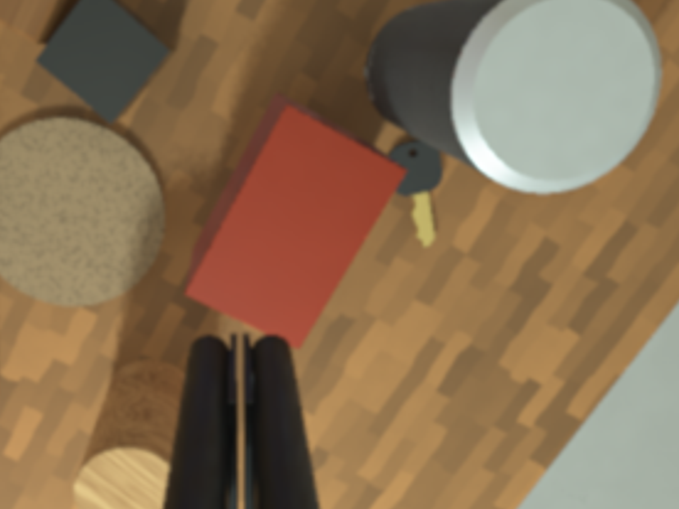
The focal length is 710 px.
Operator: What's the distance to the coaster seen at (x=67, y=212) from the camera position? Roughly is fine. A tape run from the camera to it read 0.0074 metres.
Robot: That 0.0074 metres doesn't fit this picture. I'd estimate 0.3 metres.
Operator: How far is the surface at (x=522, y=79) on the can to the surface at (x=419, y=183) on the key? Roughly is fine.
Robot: About 0.14 metres.
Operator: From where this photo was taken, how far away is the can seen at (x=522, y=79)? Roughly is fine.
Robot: About 0.18 metres.
